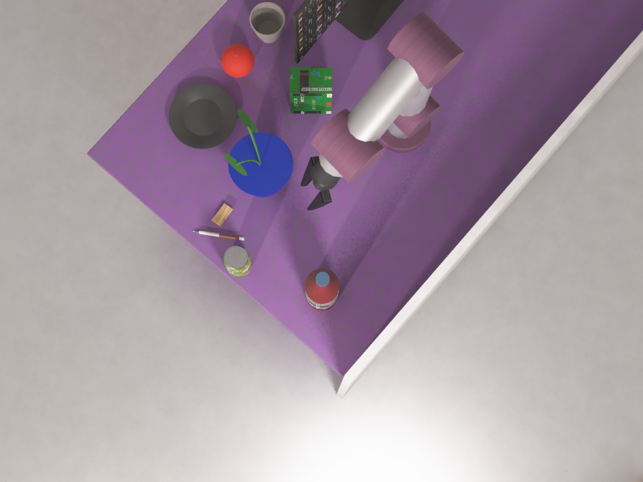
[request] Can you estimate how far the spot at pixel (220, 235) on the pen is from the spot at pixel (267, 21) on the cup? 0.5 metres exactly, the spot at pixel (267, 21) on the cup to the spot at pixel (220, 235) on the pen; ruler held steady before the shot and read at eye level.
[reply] 0.5 metres.
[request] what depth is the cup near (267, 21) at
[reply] Approximately 3 metres.
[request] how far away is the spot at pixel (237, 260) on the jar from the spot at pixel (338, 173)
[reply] Approximately 0.4 metres.
